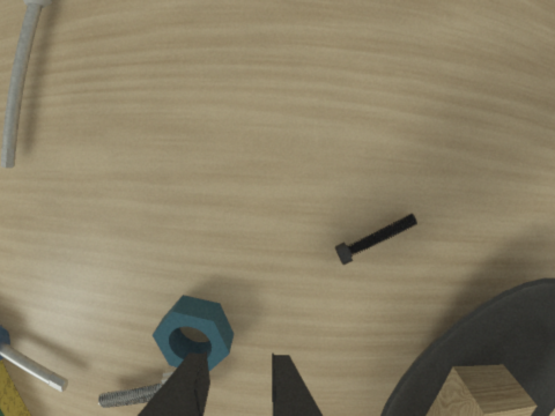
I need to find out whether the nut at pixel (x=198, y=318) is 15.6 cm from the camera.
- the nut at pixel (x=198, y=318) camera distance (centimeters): 13.5
